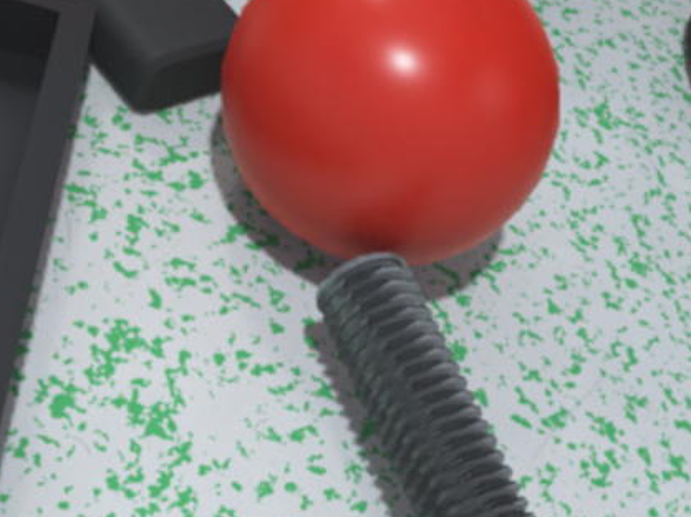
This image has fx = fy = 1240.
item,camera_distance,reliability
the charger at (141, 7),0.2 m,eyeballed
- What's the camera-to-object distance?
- 0.274 m
